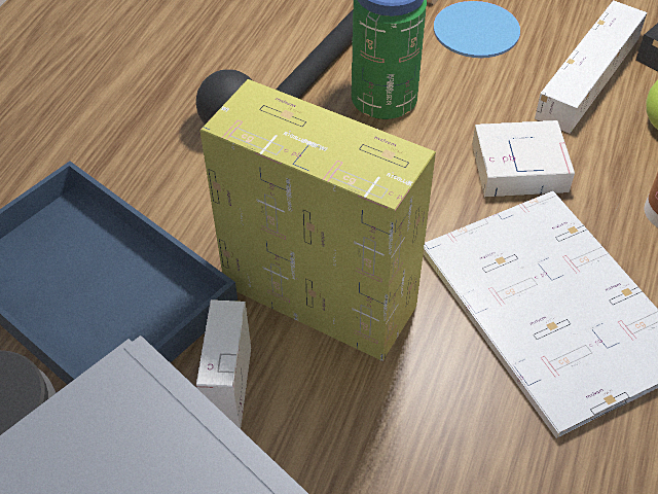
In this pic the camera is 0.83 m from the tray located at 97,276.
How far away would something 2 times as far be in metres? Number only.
1.66
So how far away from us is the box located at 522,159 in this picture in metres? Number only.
0.89
